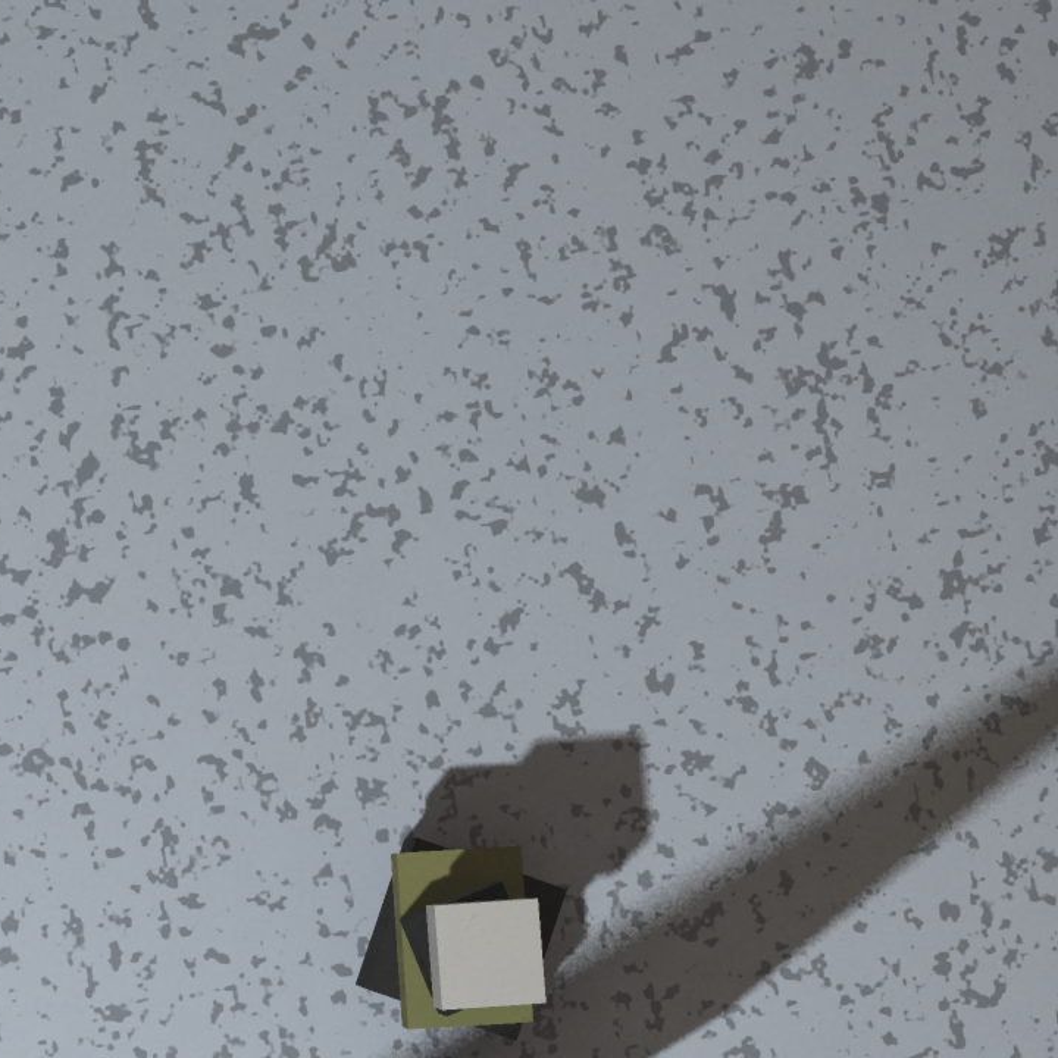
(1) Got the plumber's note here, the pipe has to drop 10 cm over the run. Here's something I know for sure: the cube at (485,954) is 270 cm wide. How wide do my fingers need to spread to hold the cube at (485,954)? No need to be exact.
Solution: About 4 cm, going by the photo. Is 270 cm a typo?
